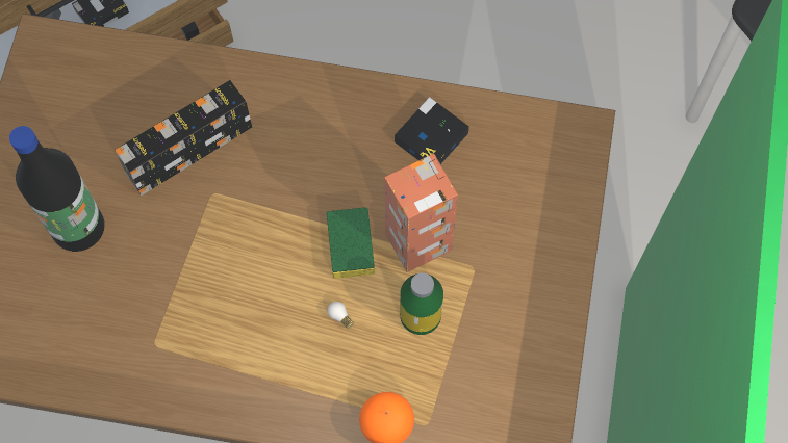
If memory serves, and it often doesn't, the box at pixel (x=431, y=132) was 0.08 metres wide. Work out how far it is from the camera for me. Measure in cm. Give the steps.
True size ≈ 7.8 cm
Endpoints: (412, 116), (451, 151)
Apparent size = √((451 - 412)² + (151 - 116)²) = 52 px
Focal length ≈ 1320 px
Distance = focal length × true size / apparent size = 1320 × 7.8 / 52 = 198.0 cm
